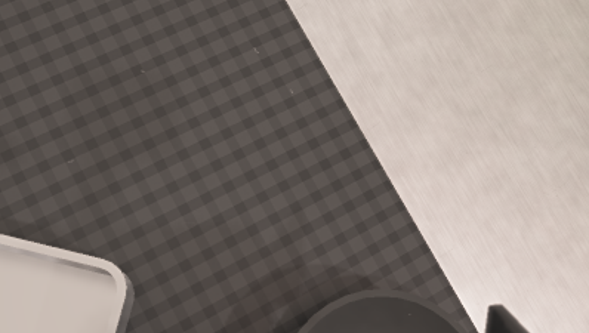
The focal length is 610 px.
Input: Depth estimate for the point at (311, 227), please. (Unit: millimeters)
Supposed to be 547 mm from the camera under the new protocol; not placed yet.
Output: 274 mm
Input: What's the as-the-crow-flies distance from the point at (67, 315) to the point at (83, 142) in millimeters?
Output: 76 mm
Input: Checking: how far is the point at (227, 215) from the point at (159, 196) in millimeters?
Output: 31 mm
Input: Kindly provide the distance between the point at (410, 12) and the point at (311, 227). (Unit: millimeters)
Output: 1038 mm
